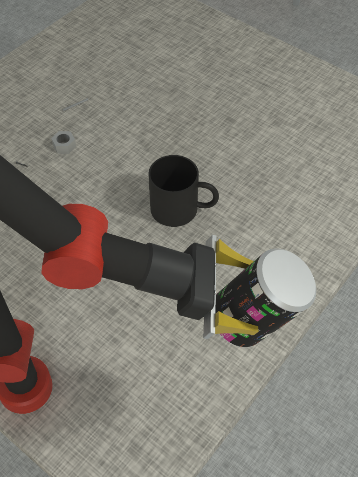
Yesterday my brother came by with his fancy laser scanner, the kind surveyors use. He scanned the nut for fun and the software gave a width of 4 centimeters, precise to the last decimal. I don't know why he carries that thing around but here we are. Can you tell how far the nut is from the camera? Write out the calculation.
Physical span = 4.0 cm (from the question)
Endpoints: (53, 144), (74, 140)
Span in pixels = sqrt((74 - 53)^2 + (144 - 140)^2) = 21 px
Focal length ≈ 650 px
Depth = focal length * physical span / span in pixels = 650 * 4.0 / 21 = 123.8 cm
